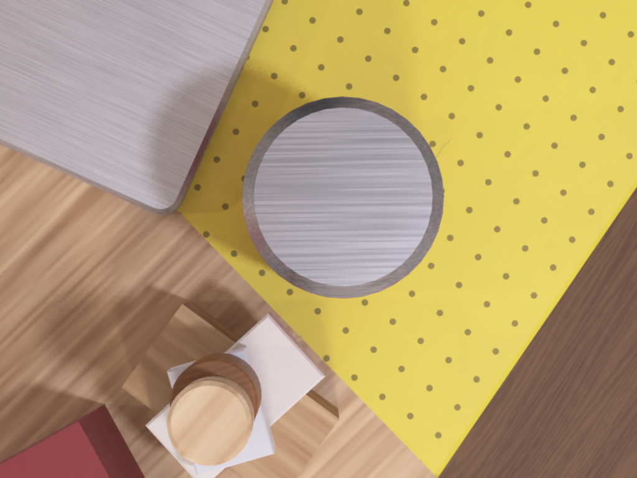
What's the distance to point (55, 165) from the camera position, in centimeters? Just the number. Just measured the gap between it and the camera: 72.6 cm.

72.6

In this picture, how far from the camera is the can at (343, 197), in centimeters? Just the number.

59.9

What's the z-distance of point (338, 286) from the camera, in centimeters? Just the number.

59.9

